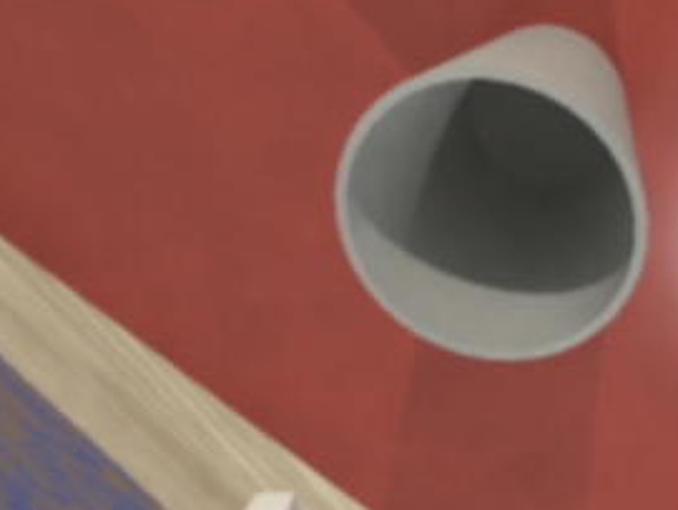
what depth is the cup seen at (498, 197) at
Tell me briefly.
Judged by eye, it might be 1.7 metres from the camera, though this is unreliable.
Approximately 0.293 metres.
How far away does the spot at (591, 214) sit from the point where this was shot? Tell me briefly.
The spot at (591, 214) sits about 0.262 metres away.
